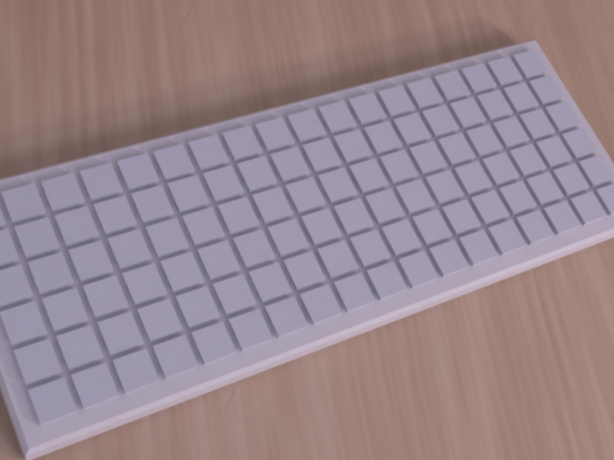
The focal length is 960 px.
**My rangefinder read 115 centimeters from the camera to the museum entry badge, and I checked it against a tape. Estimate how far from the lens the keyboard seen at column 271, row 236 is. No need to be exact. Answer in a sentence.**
The keyboard seen at column 271, row 236 is at a depth of 47 centimeters.

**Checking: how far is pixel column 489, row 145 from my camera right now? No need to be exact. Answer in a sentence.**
Relative to the camera, pixel column 489, row 145 sits at a depth of 53 centimeters.

